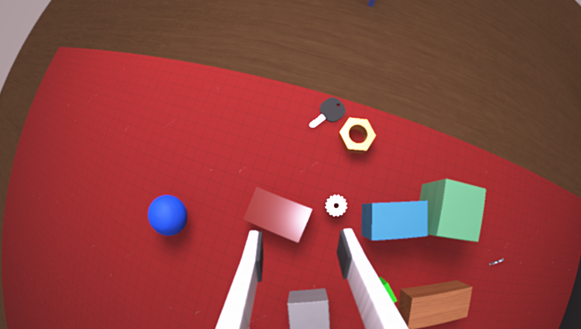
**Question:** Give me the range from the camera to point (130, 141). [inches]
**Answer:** roughly 10.7 inches

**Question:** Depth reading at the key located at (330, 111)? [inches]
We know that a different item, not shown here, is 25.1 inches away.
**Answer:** roughly 10.2 inches

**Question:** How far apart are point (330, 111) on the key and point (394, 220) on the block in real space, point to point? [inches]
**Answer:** roughly 5.2 inches

